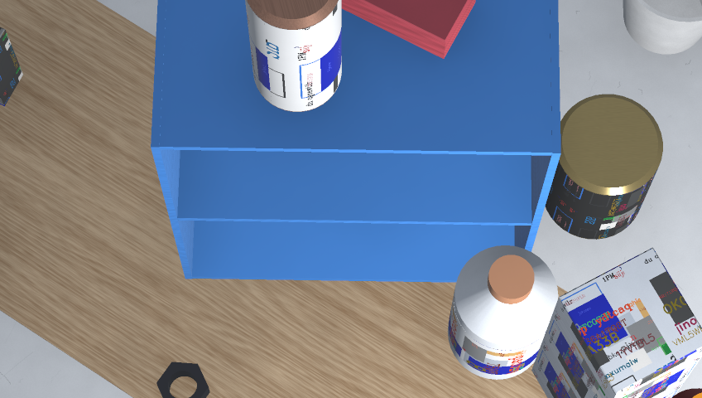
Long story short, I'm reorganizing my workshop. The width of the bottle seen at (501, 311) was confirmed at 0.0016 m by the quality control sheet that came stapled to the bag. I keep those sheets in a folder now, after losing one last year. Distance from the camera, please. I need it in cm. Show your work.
0.0016 m can't be right, so I'll go by the picture.
True span ≈ 6.6 cm
Opposite edges: (454, 294), (546, 329)
Apparent span = √((546 − 454)² + (329 − 294)²) = 98 px
Focal length ≈ 2060 px
Depth = focal length × true span ÷ apparent span = 2060 × 6.6 ÷ 98 = 138.7 cm
